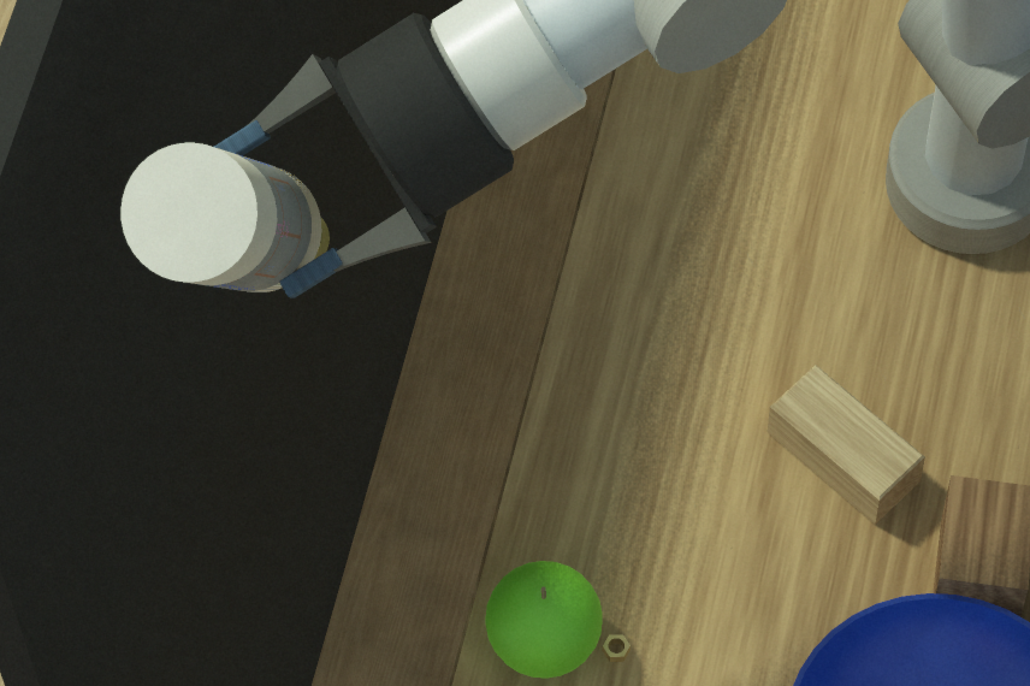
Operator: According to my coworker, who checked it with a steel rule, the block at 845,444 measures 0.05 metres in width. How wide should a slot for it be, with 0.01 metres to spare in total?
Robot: It works out to 0.06 metres.
